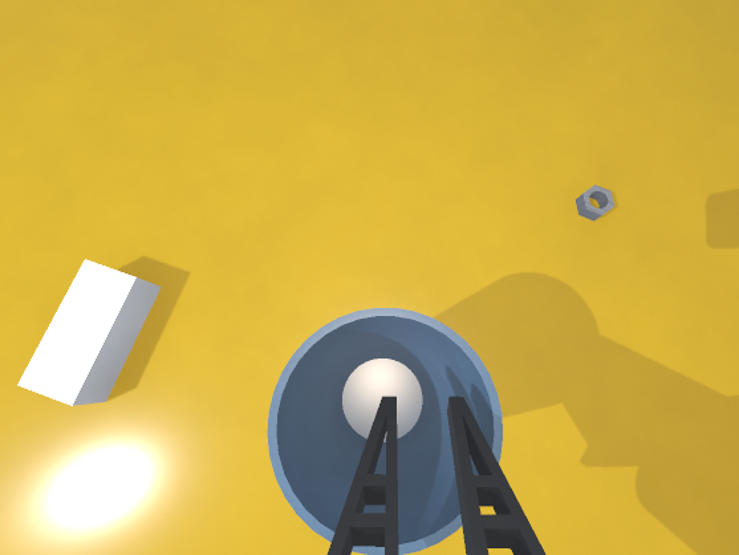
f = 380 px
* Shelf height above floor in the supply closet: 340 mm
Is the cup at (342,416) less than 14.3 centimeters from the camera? no
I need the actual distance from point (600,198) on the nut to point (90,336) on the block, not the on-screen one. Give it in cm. 33 centimeters
